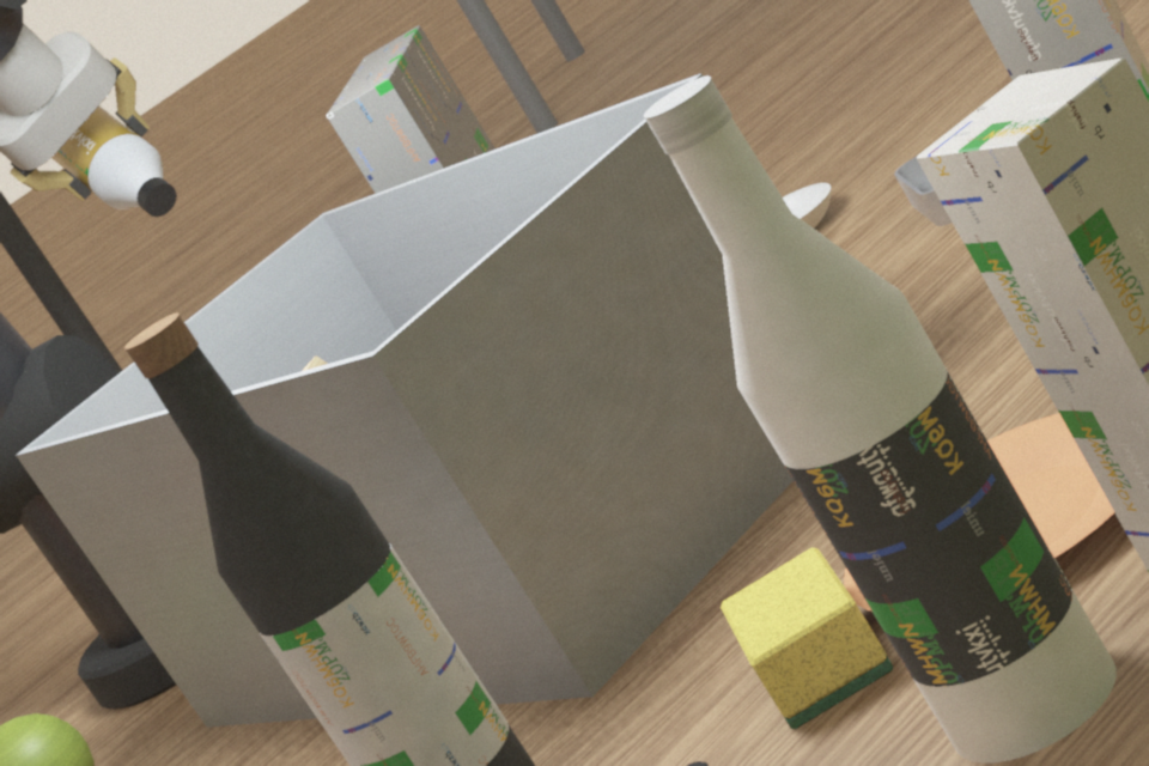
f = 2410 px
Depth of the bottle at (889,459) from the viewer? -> about 942 mm
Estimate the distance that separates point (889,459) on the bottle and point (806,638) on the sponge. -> about 185 mm
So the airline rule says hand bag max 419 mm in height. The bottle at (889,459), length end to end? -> about 305 mm
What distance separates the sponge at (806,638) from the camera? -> about 1105 mm
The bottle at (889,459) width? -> about 75 mm
